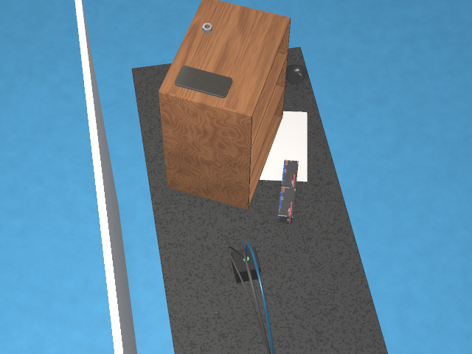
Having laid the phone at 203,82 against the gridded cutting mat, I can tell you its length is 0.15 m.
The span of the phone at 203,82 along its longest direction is 0.15 m.
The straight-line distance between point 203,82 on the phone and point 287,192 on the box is 0.52 m.
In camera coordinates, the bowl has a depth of 3.26 m.
